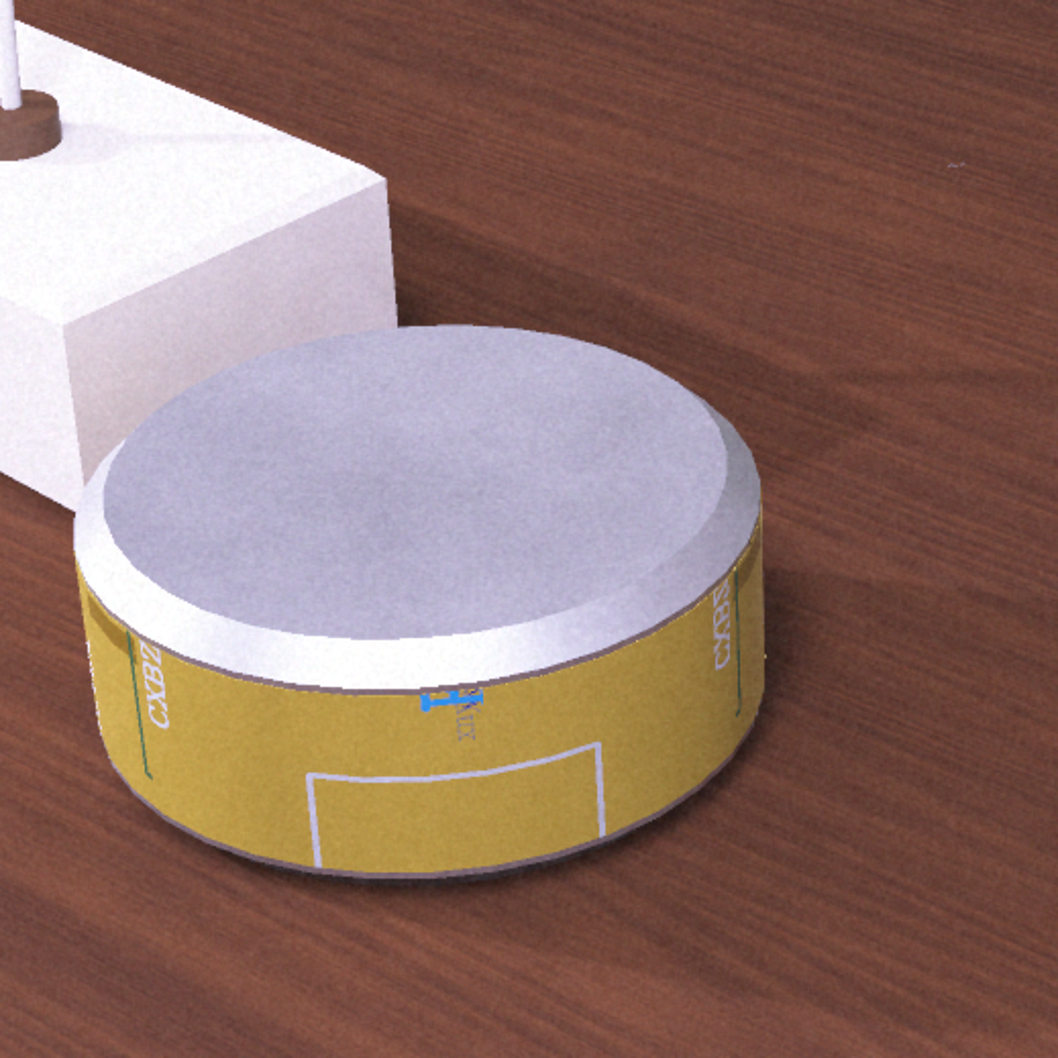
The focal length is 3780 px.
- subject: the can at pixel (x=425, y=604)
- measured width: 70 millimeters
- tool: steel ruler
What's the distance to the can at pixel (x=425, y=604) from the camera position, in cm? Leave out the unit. 37.4
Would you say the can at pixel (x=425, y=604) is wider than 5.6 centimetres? Yes
